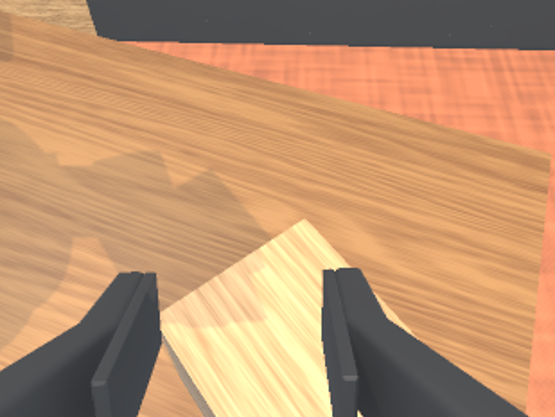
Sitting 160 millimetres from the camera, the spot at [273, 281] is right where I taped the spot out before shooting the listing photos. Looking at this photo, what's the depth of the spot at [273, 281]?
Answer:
The depth is 160 millimetres.
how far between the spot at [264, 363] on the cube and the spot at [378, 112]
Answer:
162 millimetres
